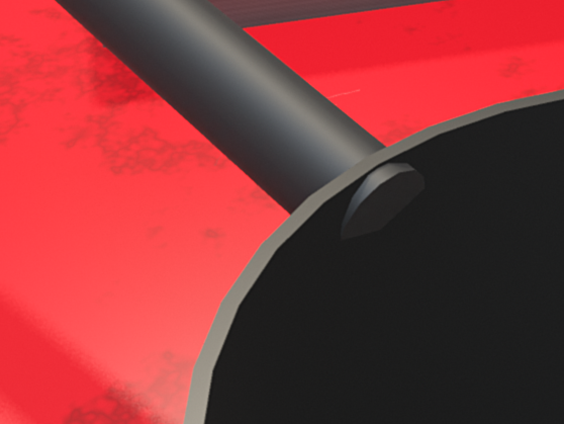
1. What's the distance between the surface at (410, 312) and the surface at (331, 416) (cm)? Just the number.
2.6
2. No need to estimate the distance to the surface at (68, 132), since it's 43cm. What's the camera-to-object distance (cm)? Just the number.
43
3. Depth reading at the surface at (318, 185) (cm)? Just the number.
24.4
